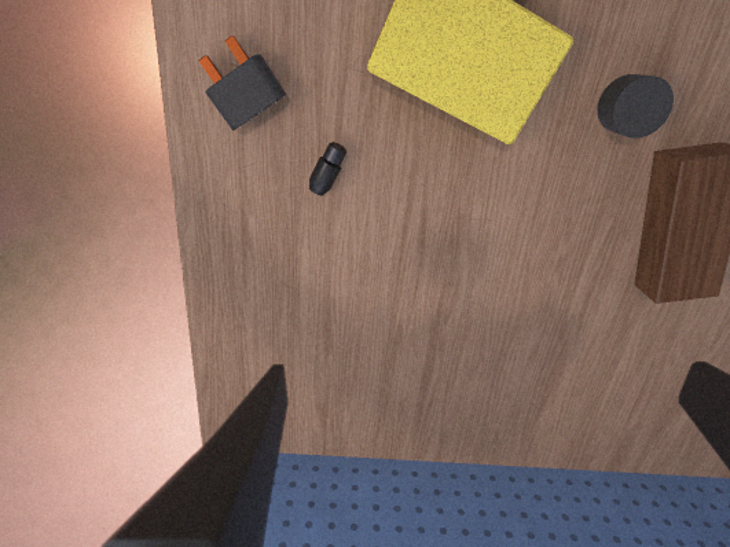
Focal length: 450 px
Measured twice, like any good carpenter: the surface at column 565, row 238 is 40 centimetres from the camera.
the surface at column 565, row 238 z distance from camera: 40 centimetres
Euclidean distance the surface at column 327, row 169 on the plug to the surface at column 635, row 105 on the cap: 22.9 centimetres
